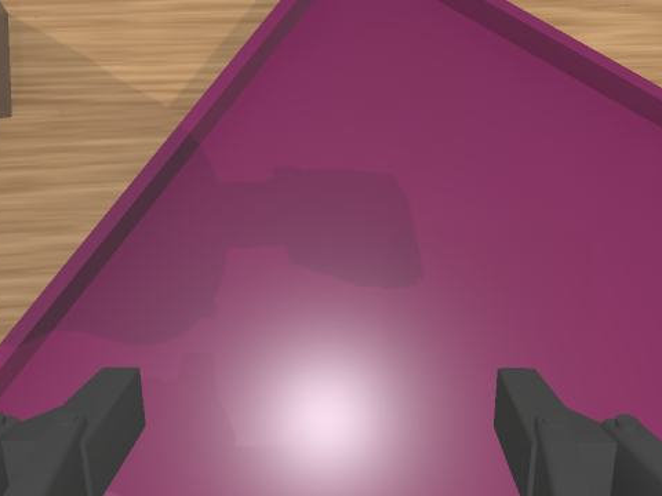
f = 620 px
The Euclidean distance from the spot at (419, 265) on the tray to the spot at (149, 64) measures 13.7 centimeters.
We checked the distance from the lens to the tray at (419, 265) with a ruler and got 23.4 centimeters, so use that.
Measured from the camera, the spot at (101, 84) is 25.3 centimeters away.
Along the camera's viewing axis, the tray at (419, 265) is 23.4 centimeters out.
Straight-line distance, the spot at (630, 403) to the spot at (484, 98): 13.2 centimeters.
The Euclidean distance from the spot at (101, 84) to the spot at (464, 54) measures 15 centimeters.
